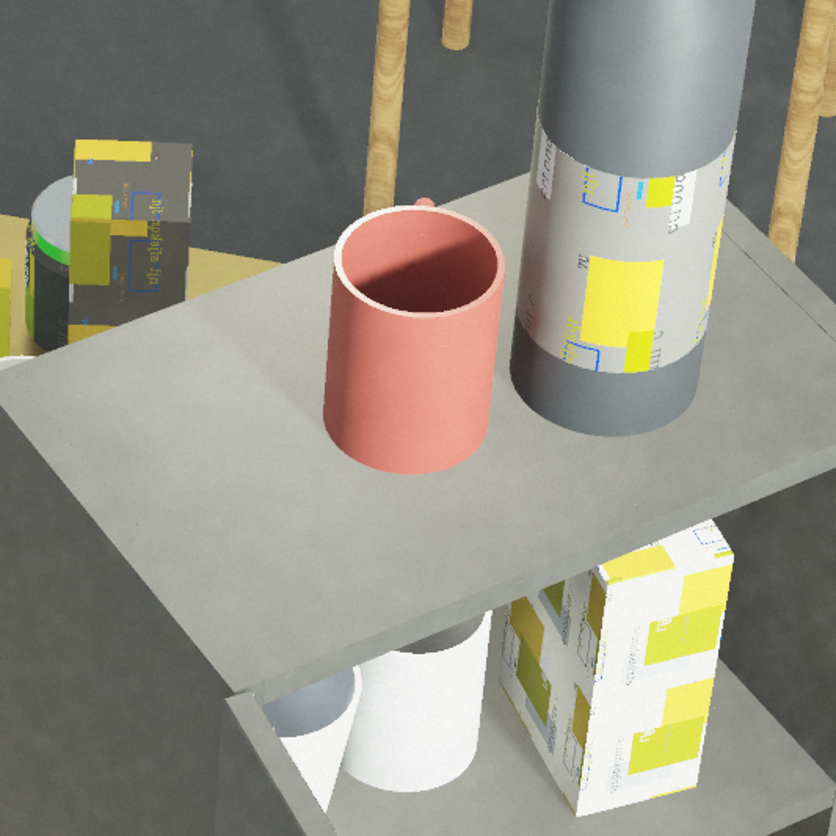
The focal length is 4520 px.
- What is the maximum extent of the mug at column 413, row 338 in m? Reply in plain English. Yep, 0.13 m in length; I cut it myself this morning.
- The longest visible dimension of the mug at column 413, row 338 is 0.13 m.
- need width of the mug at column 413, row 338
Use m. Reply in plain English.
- The physical width of the mug at column 413, row 338 comes out to 0.08 m.
